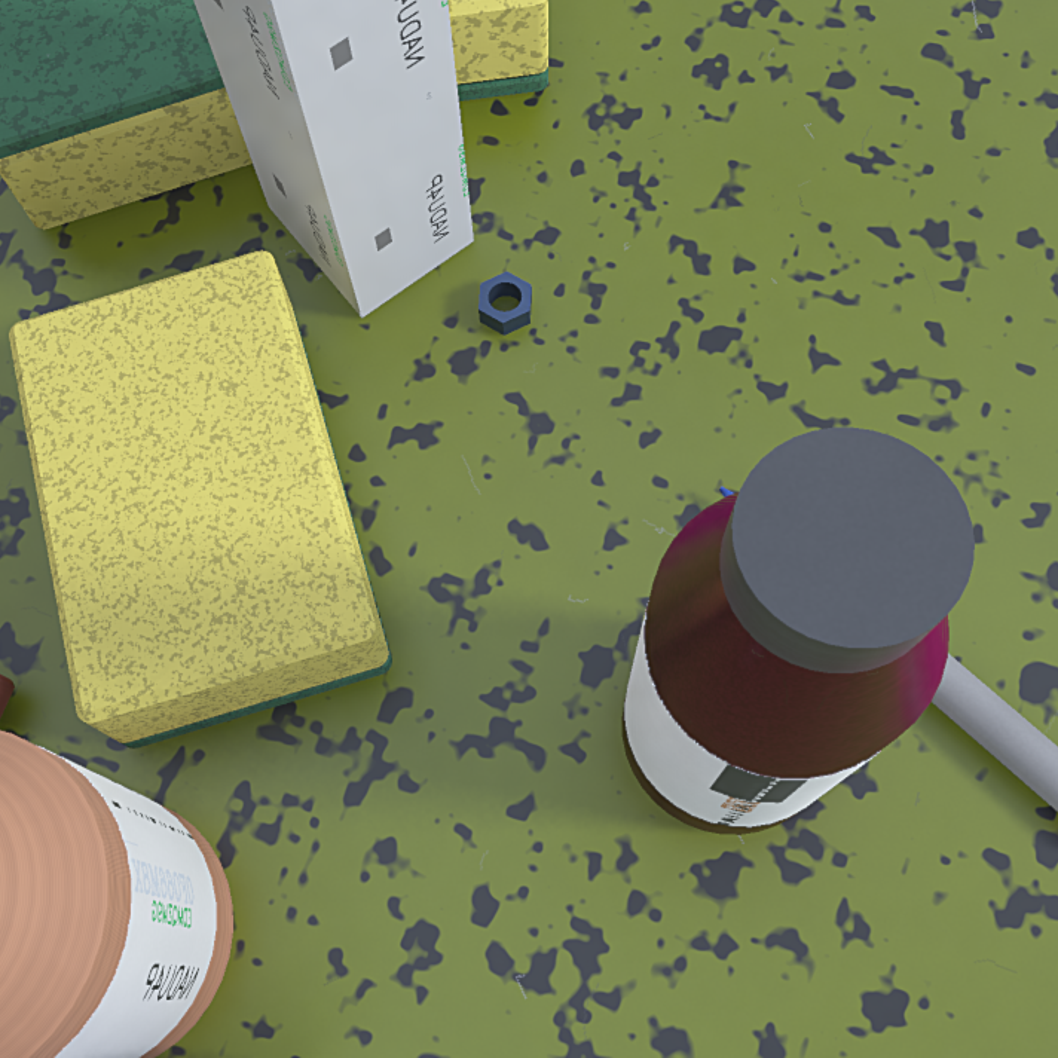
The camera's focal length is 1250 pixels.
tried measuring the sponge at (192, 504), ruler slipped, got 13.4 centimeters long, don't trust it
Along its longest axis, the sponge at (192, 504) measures 10.2 centimeters.
